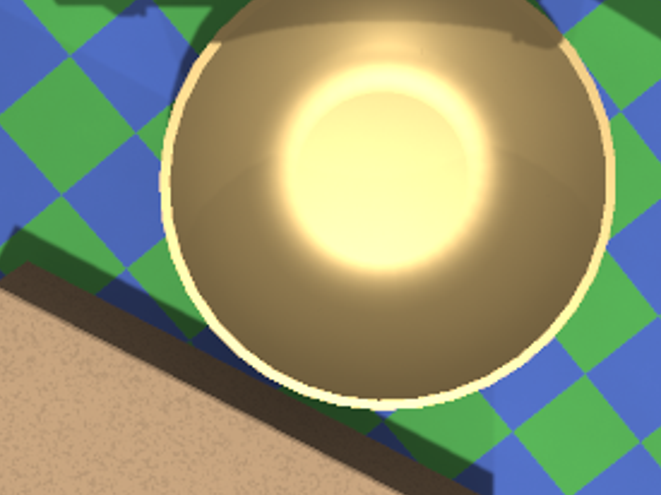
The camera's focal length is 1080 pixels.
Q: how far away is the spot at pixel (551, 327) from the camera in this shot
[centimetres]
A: roughly 33.8 cm
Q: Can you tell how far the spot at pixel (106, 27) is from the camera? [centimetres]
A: roughly 35.7 cm
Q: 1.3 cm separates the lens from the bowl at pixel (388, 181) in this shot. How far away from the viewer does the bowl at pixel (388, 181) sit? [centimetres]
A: I think there's been a mix-up: it looks like 36.3 cm, not 1.3 cm.
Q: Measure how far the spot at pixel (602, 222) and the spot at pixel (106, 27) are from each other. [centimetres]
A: roughly 17.3 cm
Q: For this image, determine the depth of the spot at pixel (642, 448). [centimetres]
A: roughly 38.5 cm
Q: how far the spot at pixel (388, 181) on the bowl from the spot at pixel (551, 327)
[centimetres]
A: roughly 7.4 cm
